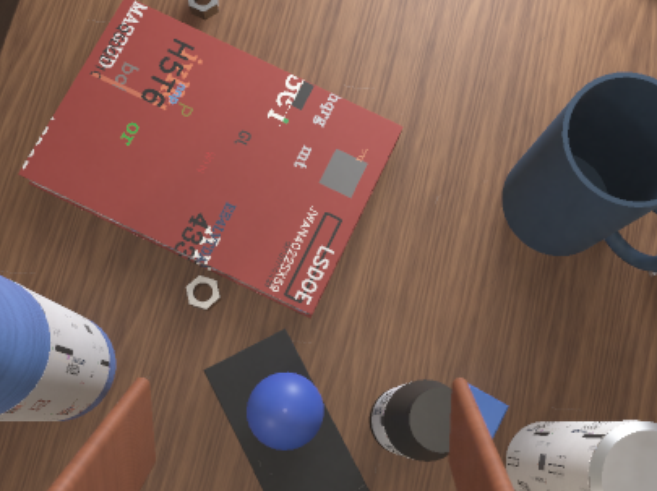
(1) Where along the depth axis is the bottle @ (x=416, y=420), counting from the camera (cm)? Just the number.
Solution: 31.7
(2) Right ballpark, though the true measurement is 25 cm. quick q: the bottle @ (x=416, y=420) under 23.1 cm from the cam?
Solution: No.
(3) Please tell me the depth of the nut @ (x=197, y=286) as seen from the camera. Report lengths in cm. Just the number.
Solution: 34.8
